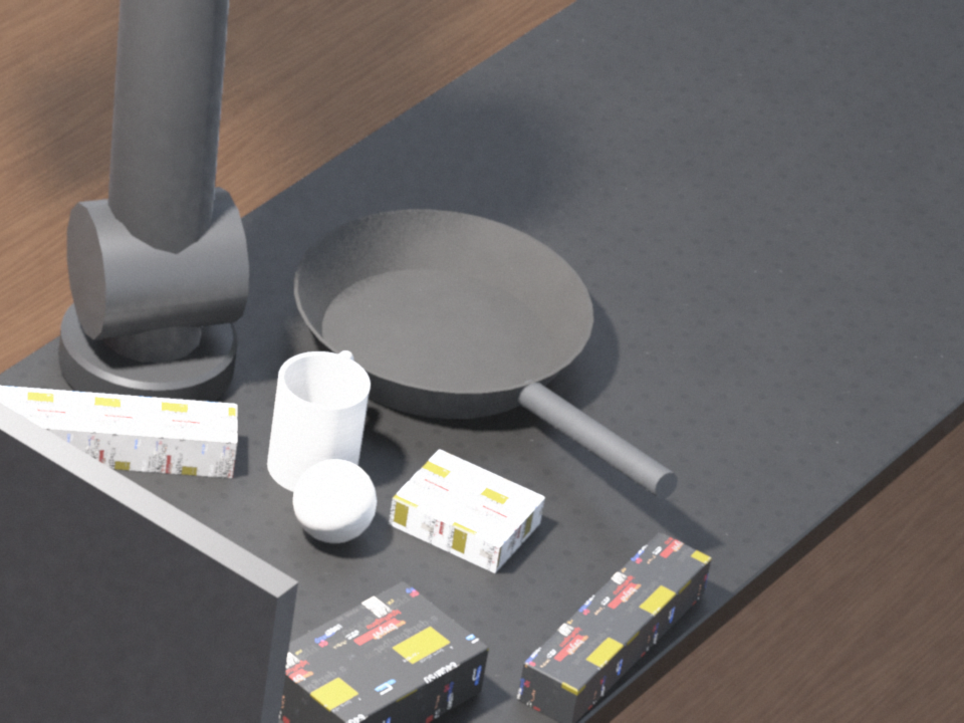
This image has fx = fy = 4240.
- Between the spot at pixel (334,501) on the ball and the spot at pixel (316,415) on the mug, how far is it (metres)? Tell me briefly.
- The distance is about 0.07 metres.
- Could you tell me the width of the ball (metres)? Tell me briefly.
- Roughly 0.06 metres.
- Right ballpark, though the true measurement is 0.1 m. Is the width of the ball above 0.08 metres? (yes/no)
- Yes.
